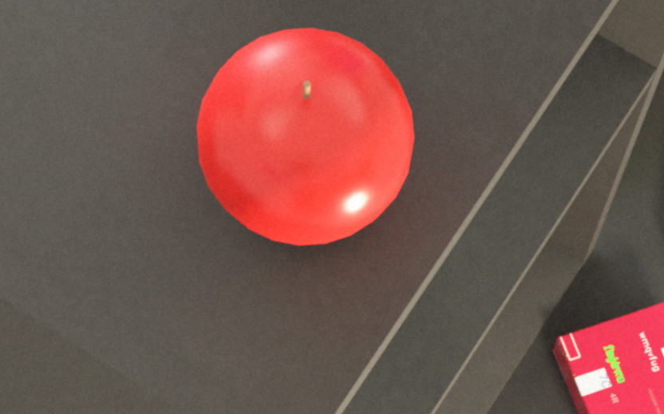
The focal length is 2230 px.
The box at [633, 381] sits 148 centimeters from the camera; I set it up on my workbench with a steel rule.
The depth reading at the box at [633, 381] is 148 centimeters.
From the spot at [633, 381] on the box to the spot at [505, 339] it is 9 centimeters.
